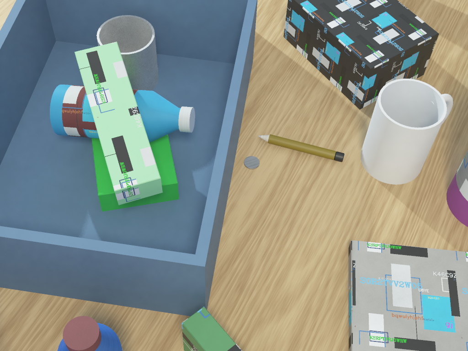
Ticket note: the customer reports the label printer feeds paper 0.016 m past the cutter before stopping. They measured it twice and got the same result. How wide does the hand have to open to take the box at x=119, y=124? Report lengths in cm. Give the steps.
Depth ≈ 69.6 cm
Edges: (96, 128), (140, 115)
Size in pixels = sqrt((140 - 96)^2 + (128 - 115)^2) = 46 px
Focal length ≈ 650 px
Real size = depth * size in pixels / focal length = 69.6 * 46 / 650 = 4.9 cm
